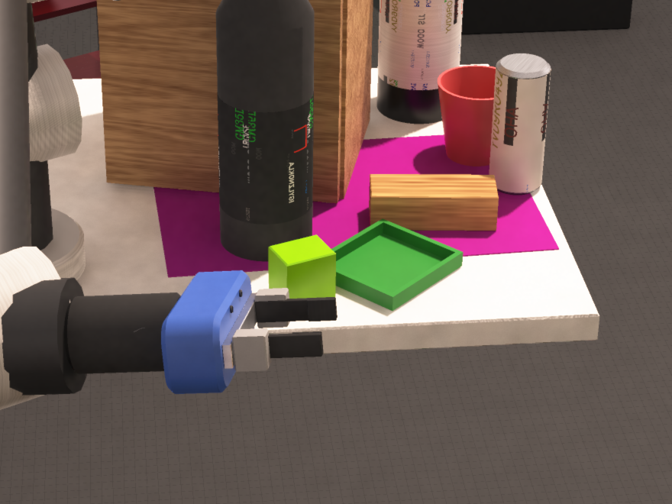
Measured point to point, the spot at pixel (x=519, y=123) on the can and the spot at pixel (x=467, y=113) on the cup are 0.07 meters apart.
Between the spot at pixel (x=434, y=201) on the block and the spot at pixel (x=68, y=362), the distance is 0.62 meters.
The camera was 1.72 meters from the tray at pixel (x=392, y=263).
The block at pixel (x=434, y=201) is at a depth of 1.76 meters.
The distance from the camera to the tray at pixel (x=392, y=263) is 1.72 meters.
